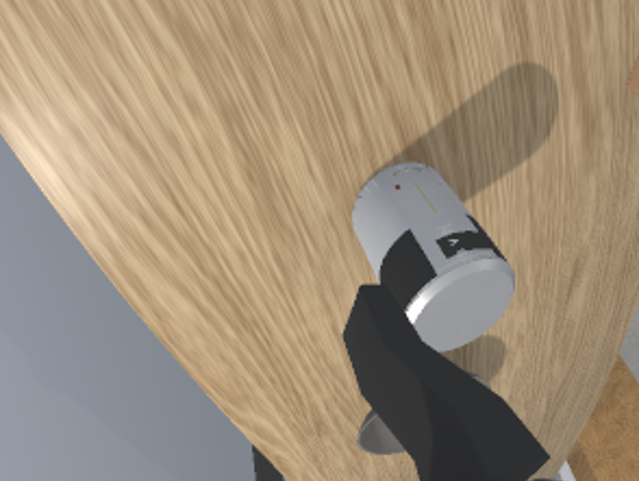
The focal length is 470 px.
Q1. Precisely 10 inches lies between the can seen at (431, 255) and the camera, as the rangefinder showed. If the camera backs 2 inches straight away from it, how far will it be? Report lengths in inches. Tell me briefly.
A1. That would be 12 inches.

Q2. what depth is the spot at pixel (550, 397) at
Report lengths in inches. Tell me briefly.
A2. It's 27 inches away.

